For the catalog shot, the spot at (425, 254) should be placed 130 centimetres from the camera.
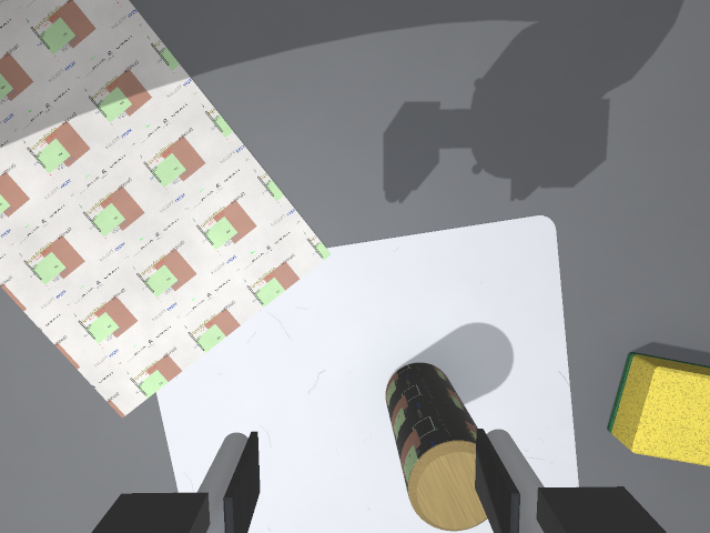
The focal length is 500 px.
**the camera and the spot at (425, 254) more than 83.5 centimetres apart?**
Nope.

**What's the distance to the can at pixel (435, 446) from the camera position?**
The camera is 26.8 centimetres from the can at pixel (435, 446).

